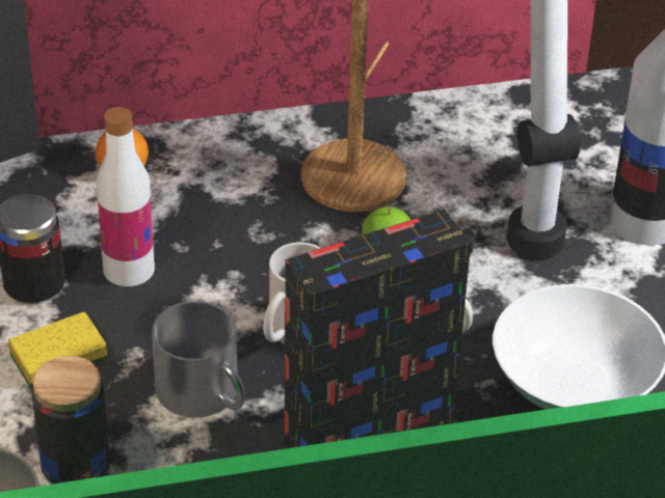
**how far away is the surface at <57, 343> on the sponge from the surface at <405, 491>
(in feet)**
1.7 ft

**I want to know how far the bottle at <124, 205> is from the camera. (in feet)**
6.9 ft

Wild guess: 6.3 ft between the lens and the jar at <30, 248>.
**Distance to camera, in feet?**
6.9 ft

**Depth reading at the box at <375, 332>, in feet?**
6.1 ft

